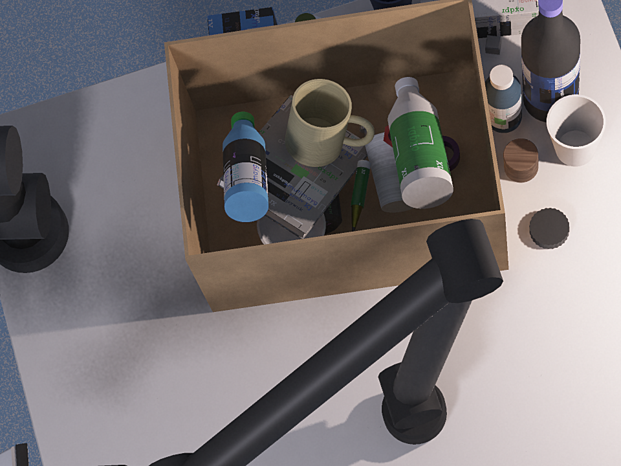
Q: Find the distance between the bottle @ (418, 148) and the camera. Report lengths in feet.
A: 8.4 ft.
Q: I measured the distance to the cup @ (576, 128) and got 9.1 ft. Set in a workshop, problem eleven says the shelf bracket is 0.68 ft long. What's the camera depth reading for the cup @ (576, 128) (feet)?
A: I'll go with the given 9.1 ft.
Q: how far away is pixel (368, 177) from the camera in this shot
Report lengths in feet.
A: It's 8.8 ft away.
